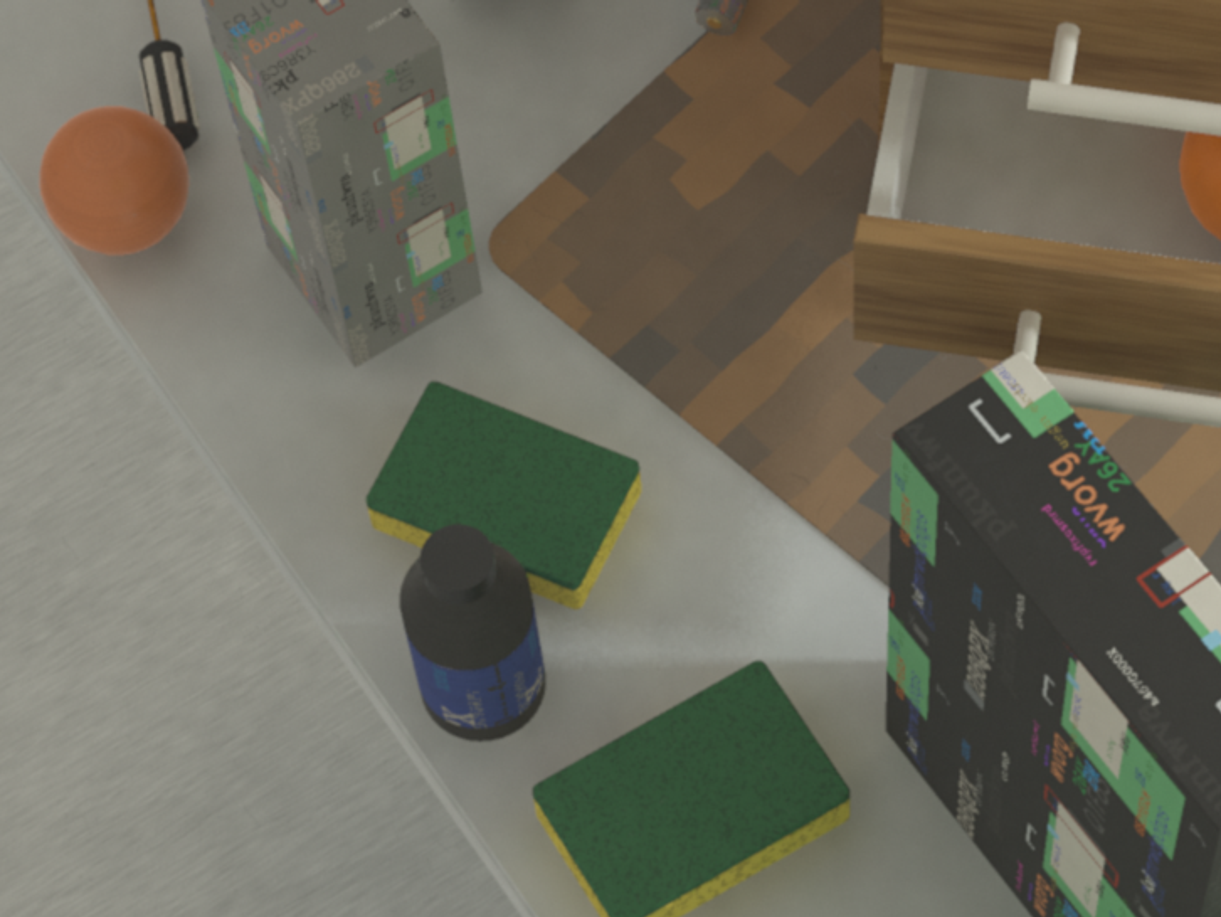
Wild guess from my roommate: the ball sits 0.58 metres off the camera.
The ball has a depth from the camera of 1.72 metres.
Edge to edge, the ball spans 0.07 metres.
